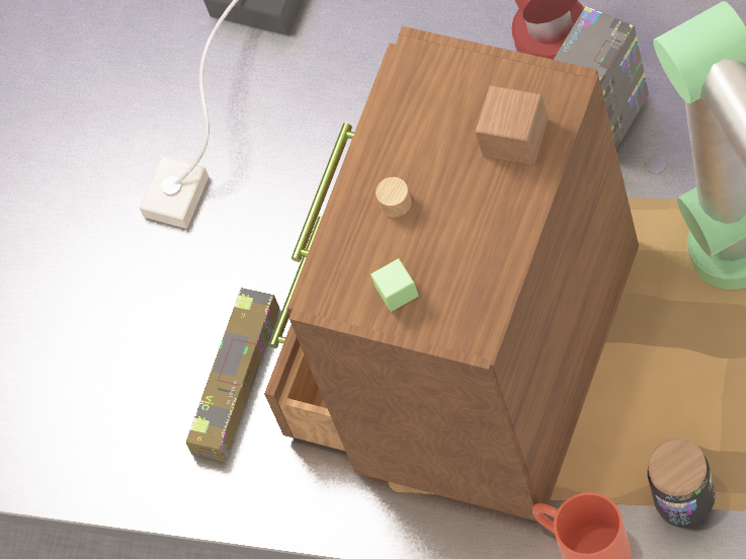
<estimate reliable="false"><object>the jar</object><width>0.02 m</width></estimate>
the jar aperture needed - 0.06 m
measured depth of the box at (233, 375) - 4.38 m
